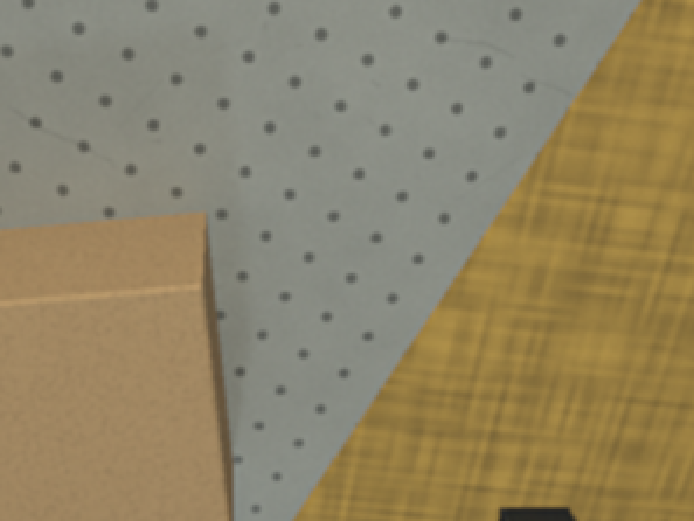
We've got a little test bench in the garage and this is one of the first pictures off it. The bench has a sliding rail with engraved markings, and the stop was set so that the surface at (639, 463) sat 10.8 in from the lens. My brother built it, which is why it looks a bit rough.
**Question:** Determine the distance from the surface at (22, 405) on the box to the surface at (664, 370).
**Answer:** 6.5 in

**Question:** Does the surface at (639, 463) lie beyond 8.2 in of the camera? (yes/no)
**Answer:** yes

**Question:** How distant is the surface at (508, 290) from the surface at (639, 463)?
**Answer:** 2.6 in

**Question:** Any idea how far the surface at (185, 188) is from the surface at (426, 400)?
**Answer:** 3.4 in

